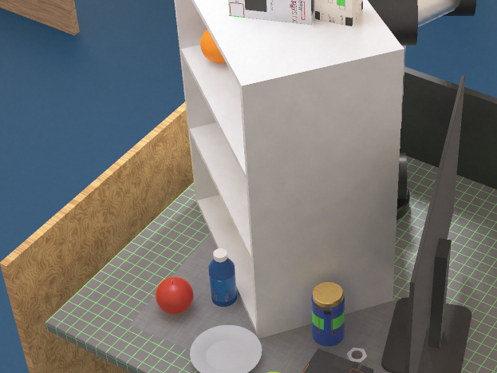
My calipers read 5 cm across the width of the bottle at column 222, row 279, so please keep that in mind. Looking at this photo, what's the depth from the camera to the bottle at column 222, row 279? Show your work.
Real size ≈ 5.0 cm, as given
Edges: (210, 278), (234, 276)
Size in pixels = √((234 − 210)² + (278 − 276)²) = 24 px
Focal length ≈ 1200 px
Depth = focal length × real size / size in pixels = 1200 × 5.0 / 24 = 250.0 cm
